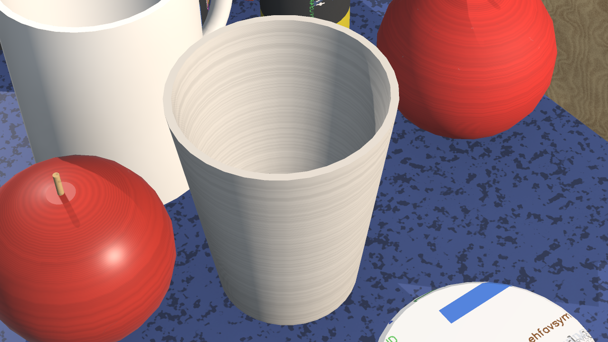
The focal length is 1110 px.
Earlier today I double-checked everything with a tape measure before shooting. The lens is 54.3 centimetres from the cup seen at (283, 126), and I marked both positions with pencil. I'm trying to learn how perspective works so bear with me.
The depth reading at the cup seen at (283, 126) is 54.3 centimetres.
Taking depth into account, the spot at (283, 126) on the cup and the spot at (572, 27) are 37.6 centimetres apart.
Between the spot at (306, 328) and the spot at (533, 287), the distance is 11.5 centimetres.
